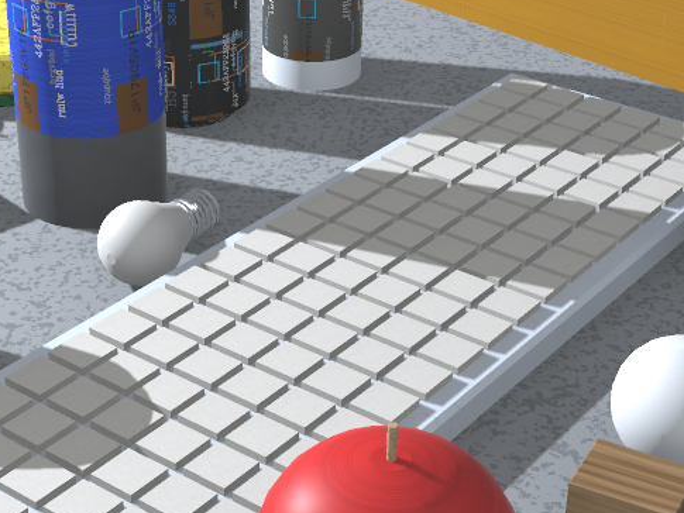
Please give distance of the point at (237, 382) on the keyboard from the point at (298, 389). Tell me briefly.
roughly 0.02 m
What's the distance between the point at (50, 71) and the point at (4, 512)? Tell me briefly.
Somewhere around 0.207 m.
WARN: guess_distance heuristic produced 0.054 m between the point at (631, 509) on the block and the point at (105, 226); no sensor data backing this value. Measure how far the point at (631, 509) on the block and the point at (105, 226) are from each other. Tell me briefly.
Close to 0.228 m.
